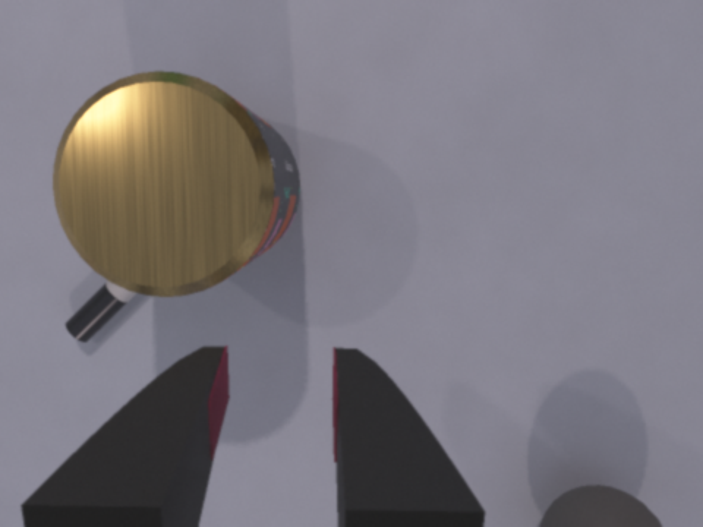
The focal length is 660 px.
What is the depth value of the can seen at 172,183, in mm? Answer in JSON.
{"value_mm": 210}
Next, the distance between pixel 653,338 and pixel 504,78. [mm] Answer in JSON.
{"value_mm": 144}
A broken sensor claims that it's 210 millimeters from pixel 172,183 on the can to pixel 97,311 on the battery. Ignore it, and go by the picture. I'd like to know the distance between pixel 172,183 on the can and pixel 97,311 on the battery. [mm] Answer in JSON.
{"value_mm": 130}
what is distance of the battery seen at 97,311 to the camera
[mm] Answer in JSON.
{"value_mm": 313}
